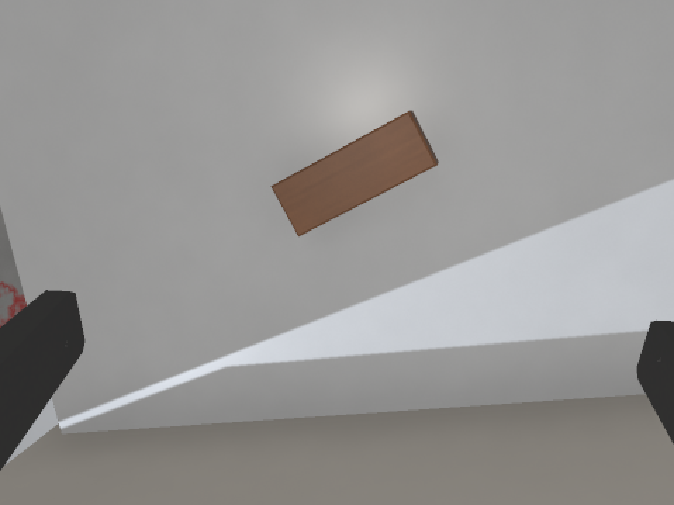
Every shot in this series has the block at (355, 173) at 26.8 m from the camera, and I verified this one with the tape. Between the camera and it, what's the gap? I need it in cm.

About 26.8cm, going by the photo. Is 26.8 m a typo?

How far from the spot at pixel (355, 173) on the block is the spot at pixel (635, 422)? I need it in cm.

16.8cm.

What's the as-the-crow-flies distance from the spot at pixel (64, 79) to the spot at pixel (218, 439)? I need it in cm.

20cm.

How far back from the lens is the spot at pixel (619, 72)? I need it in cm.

25.2cm.

